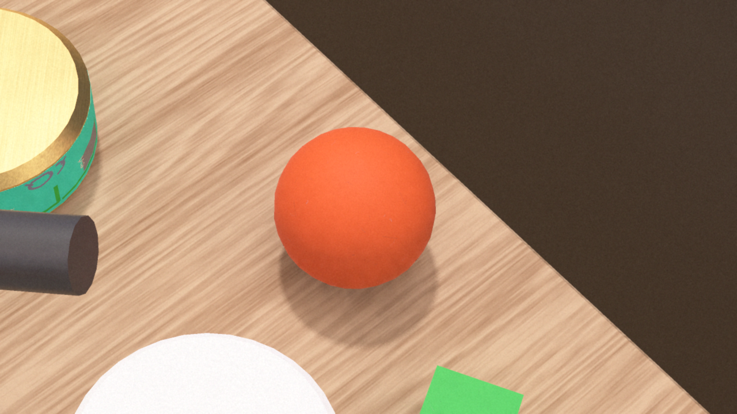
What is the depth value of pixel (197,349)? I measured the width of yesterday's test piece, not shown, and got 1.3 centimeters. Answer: 33.7 centimeters.
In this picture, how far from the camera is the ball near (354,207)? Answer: 48.1 centimeters.
